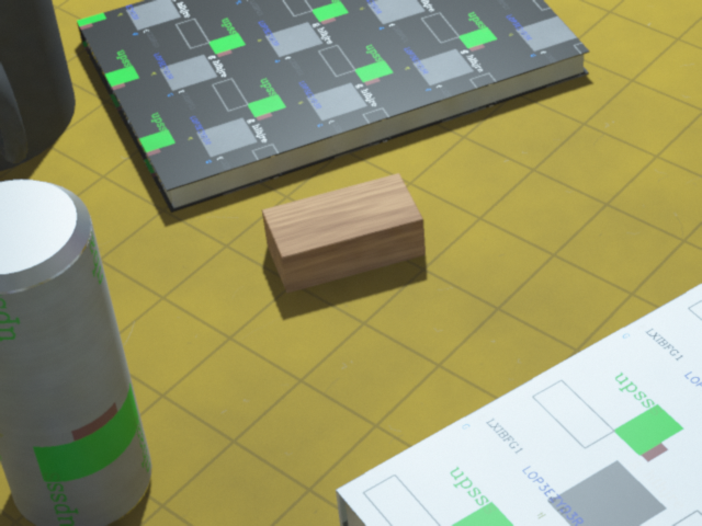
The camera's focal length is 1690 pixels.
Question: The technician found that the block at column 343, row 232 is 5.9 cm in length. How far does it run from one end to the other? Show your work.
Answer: Actual span = 5.9 cm (as stated)
No estimate is needed, so the answer is 5.9 cm.
